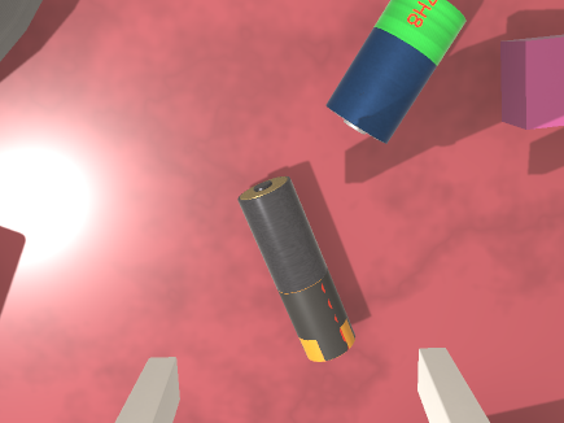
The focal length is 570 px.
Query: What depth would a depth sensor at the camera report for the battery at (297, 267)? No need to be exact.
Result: 21cm
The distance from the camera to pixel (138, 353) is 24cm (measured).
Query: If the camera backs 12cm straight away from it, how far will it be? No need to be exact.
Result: 36cm
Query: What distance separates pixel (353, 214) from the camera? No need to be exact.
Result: 23cm
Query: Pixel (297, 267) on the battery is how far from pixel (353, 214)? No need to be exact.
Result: 3cm
